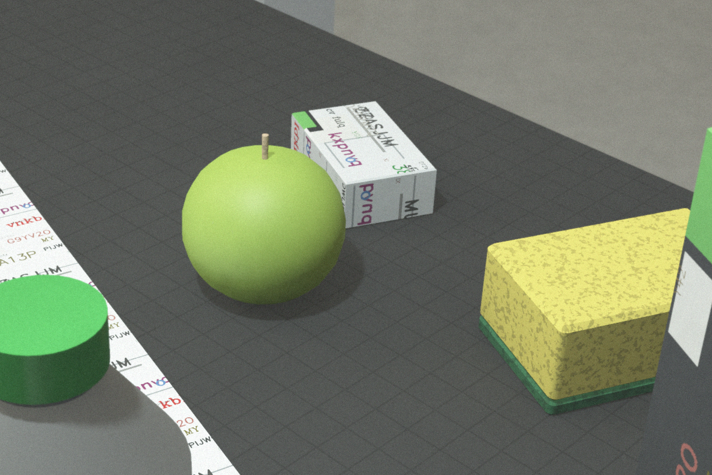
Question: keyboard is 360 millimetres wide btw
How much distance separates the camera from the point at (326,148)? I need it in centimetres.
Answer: 62.2 centimetres.

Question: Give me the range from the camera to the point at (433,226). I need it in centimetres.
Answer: 61.6 centimetres.

